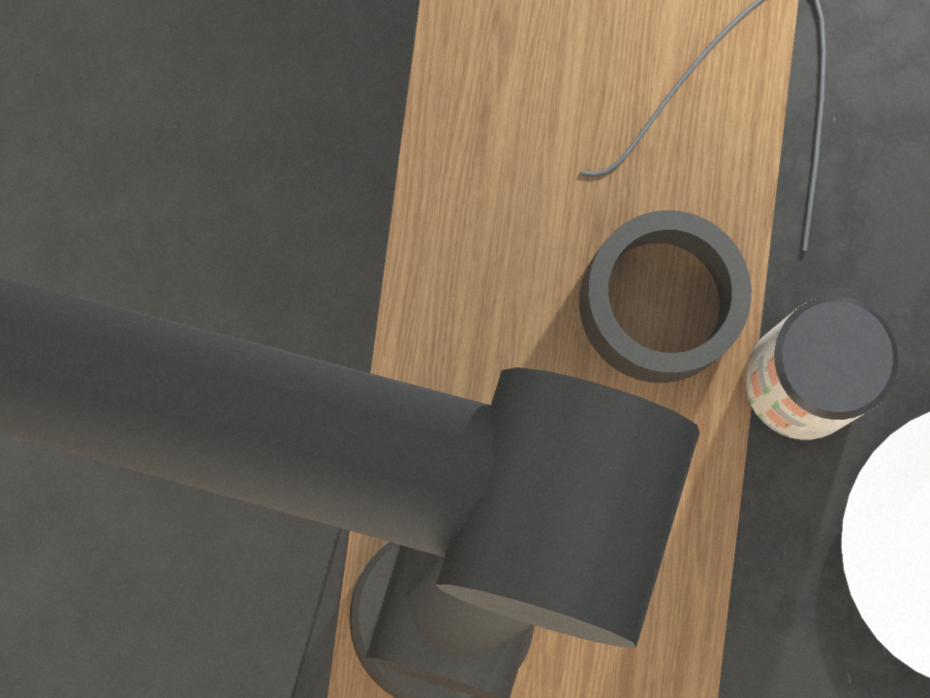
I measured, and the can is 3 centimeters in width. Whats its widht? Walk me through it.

Physical span = 3.0 cm, as given
So the width is 3.0 cm.
